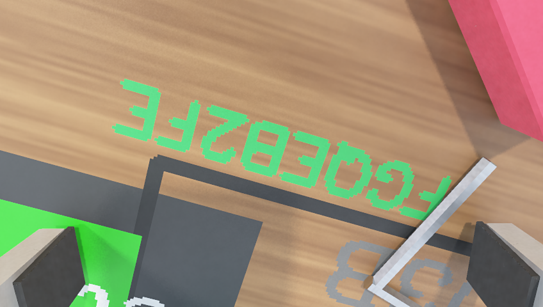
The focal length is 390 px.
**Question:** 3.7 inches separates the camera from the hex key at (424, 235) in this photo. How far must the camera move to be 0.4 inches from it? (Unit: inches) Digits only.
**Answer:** 3.3

